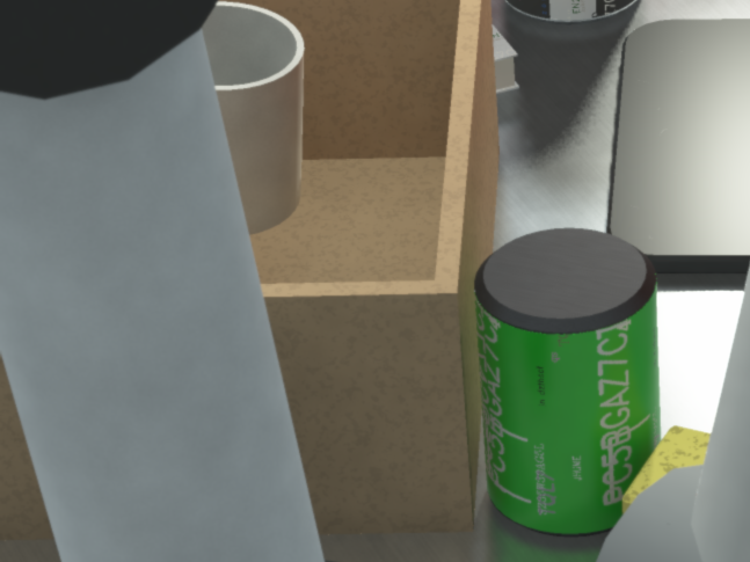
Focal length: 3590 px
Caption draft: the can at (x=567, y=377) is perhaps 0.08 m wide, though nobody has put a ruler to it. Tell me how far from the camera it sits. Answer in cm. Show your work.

Real span ≈ 7.3 cm
Edge pixels: (481, 385), (659, 379)
Span in the image = √((659 - 481)² + (385 - 379)²) = 178 px
Depth = focal length · real span / span in the image = 3590 · 7.3 / 178 = 147.2 cm
